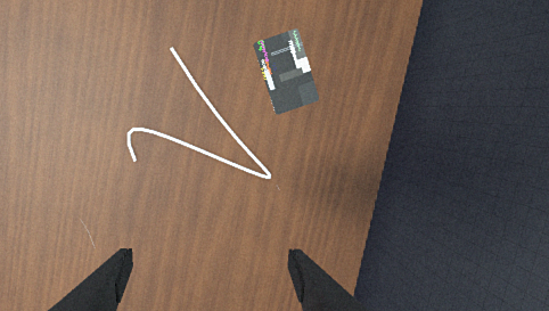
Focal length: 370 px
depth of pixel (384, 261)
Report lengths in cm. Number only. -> 96.8
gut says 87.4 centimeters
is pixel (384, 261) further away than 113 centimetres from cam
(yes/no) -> No.
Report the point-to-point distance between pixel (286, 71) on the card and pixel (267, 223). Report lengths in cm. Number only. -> 18.2
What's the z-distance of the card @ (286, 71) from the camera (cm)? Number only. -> 42.4
